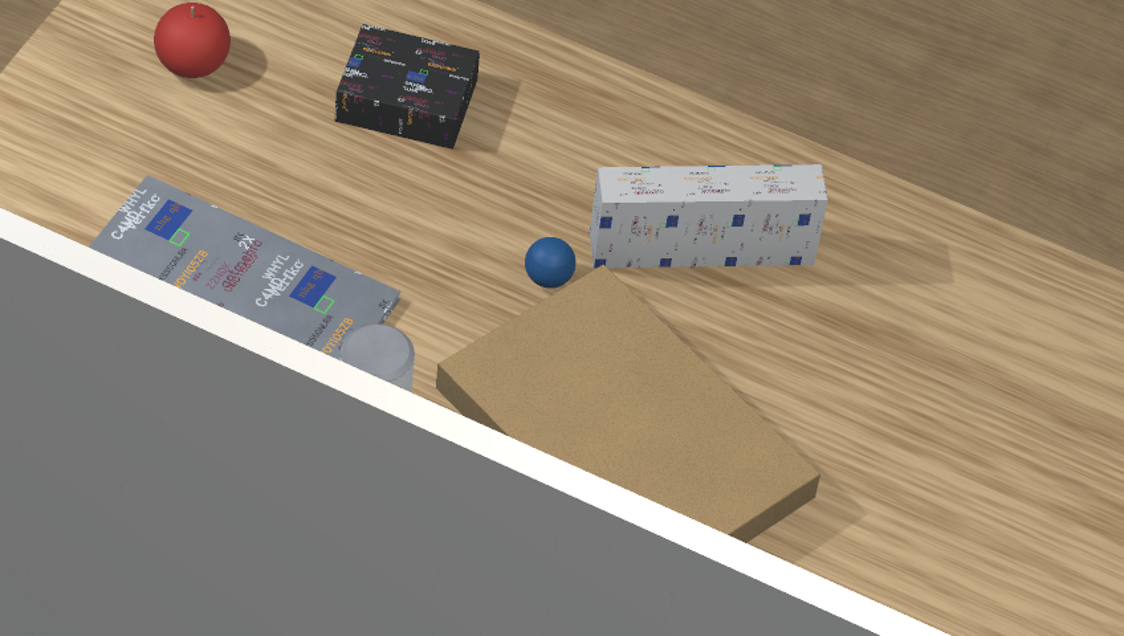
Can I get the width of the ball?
Roughly 0.04 meters.
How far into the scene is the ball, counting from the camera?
That's 2.8 meters.
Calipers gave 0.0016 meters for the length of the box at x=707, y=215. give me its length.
That 0.0016 meters doesn't fit this picture. I'd estimate 0.18 meters.
